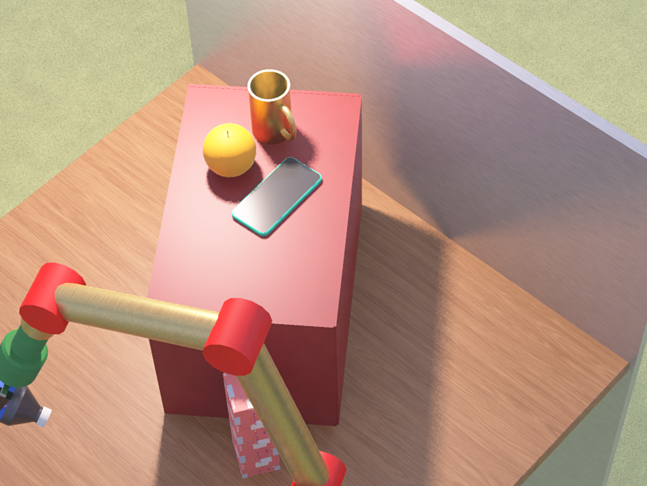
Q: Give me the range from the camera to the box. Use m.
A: 2.36
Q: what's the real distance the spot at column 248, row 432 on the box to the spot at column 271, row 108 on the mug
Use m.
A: 0.51
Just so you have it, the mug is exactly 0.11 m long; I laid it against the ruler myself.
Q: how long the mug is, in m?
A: 0.11
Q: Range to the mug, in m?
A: 2.26
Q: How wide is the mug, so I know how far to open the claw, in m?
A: 0.06
